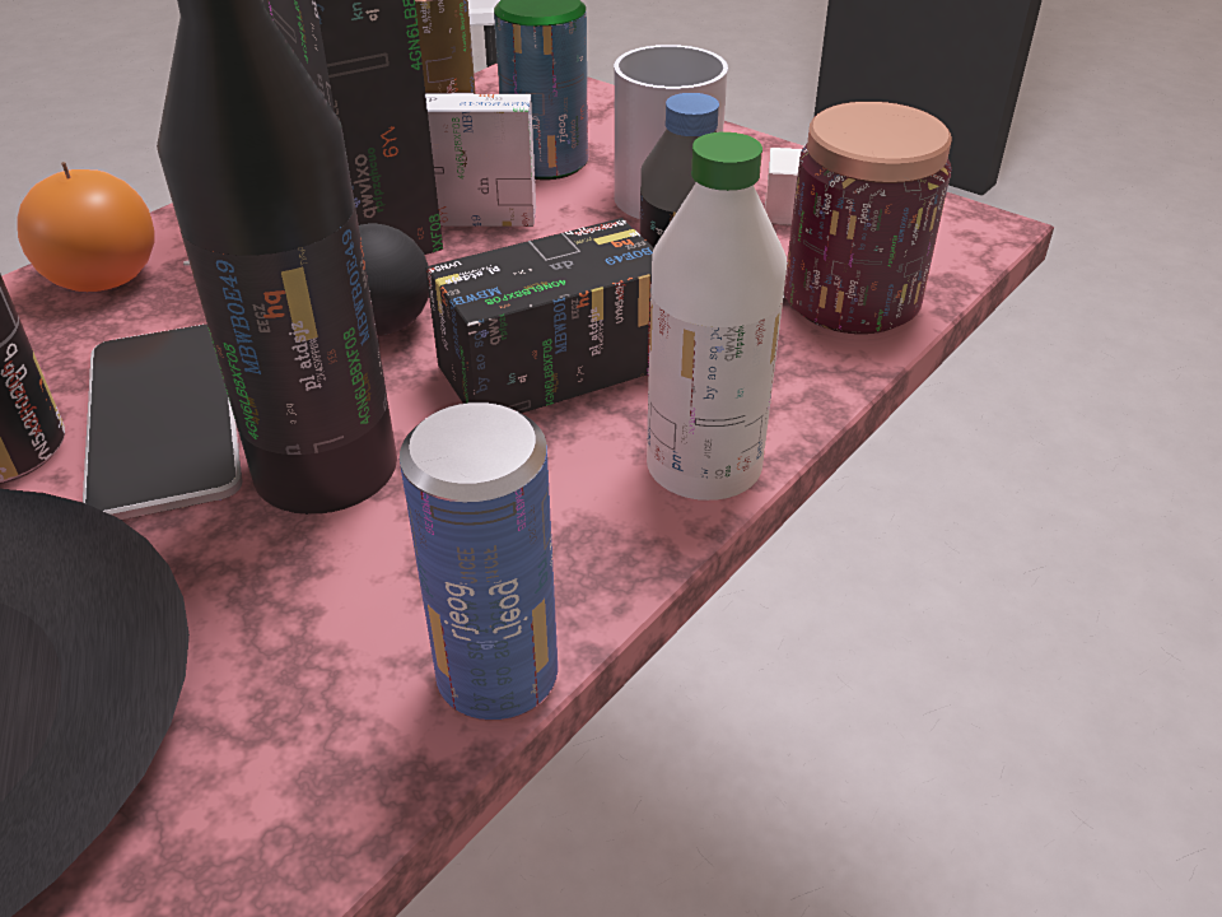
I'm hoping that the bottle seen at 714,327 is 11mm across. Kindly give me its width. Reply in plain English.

Maybe 60mm.

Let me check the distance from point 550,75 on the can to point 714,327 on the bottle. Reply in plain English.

I get 367mm.

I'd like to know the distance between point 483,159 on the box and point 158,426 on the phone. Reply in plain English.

About 288mm, straight-line.

